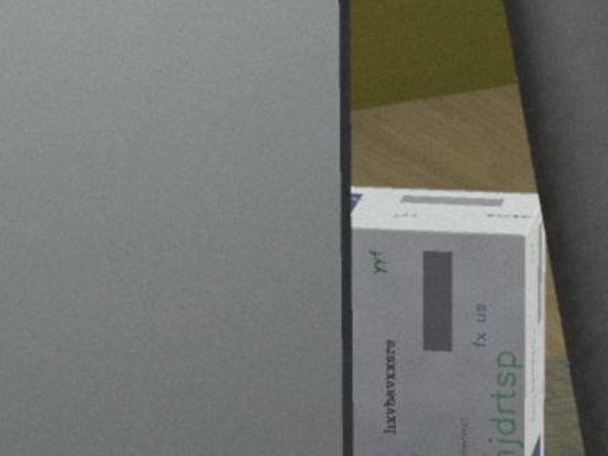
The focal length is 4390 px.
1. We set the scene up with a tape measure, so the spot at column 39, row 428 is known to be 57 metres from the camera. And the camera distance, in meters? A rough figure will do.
It looks closer to 1.4 metres, so I'd double-check that 57 metres.
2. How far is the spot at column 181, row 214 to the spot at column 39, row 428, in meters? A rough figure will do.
0.1 metres
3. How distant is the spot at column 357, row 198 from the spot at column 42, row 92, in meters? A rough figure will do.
0.5 metres
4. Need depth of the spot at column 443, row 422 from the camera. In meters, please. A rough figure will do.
1.8 metres
